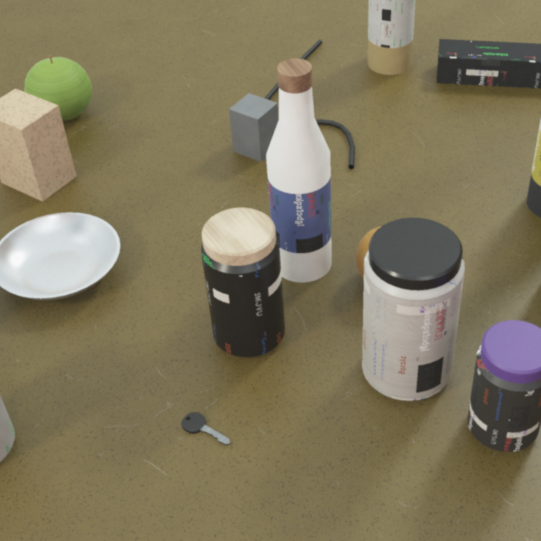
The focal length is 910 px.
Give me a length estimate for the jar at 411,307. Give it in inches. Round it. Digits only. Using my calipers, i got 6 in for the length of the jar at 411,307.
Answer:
6
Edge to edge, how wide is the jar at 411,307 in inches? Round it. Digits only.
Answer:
3
